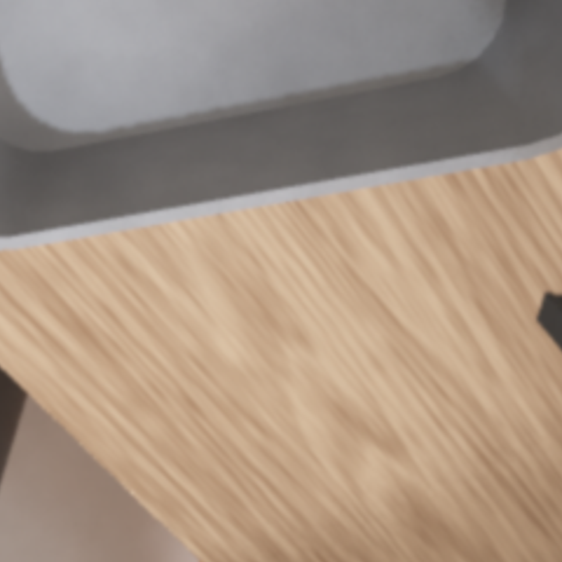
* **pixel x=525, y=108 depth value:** 19.4 cm.
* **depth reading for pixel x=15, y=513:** 48.9 cm.
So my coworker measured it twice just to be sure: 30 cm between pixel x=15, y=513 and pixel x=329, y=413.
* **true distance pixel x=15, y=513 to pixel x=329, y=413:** 30 cm.
